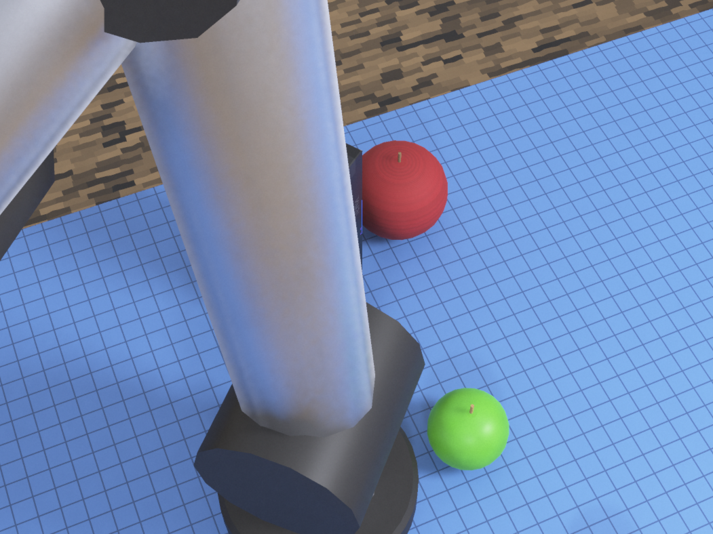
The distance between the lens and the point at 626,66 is 1.043 m.
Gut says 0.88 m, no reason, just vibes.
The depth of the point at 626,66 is 1.043 m.
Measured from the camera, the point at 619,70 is 1.04 m away.
